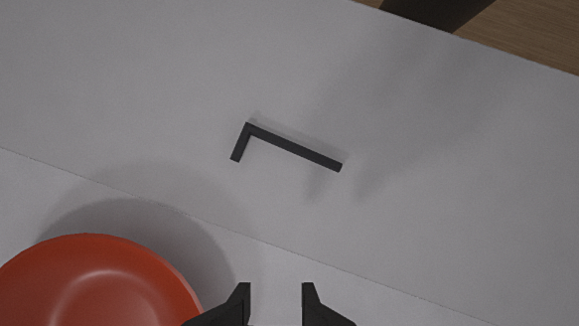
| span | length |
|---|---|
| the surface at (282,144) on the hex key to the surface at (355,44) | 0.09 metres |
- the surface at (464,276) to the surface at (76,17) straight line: 0.335 metres
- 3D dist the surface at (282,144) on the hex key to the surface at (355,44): 0.09 metres
